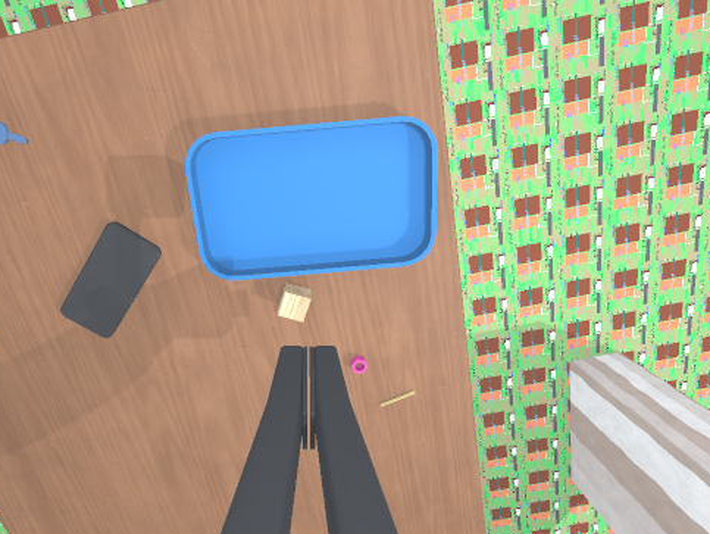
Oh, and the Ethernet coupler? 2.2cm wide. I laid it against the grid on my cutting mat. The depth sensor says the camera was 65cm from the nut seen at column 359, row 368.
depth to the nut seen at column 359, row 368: 65cm.
